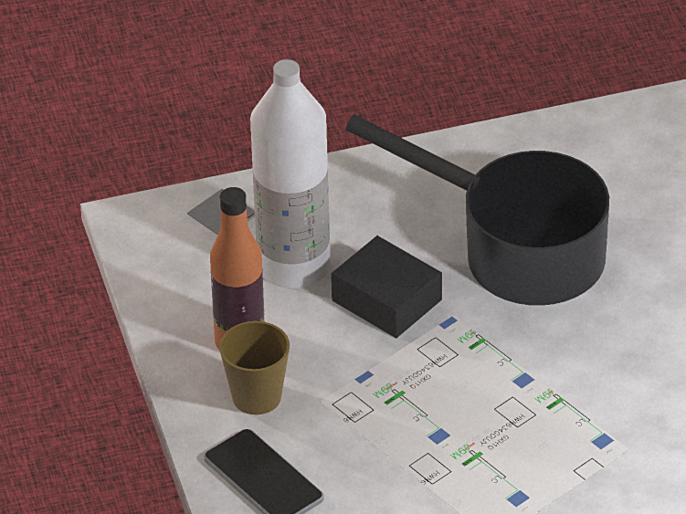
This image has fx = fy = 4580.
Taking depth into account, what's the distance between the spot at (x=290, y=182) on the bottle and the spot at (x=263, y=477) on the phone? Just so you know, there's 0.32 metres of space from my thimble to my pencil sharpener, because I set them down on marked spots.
0.36 metres or so.
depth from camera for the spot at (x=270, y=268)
Roughly 5.43 metres.
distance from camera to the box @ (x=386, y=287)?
Depth: 5.37 metres.
